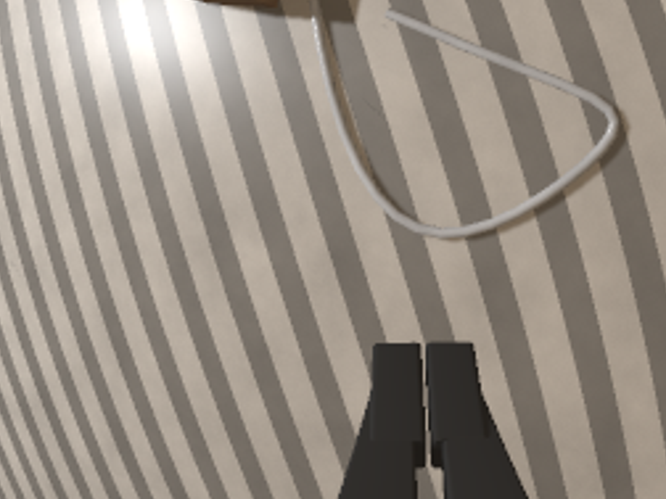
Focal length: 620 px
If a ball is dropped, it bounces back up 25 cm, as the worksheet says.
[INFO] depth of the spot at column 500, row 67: 30.8 cm
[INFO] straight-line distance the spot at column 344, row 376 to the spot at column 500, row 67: 20.3 cm
